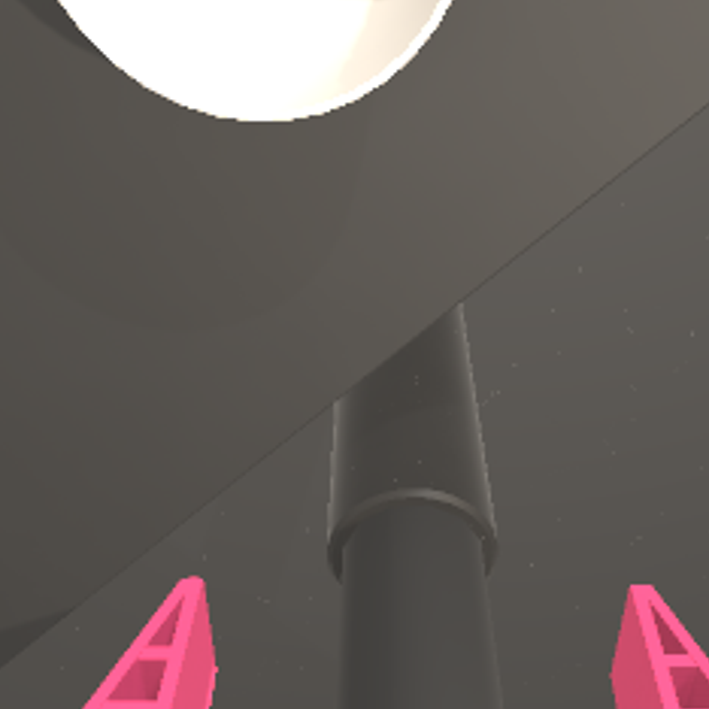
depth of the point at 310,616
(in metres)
Roughly 1.665 metres from the viewpoint.
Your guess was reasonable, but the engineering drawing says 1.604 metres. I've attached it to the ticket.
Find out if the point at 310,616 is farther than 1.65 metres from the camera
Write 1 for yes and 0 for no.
0
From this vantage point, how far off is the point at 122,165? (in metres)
The depth is 0.411 metres.
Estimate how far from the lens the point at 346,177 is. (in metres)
0.411 metres.
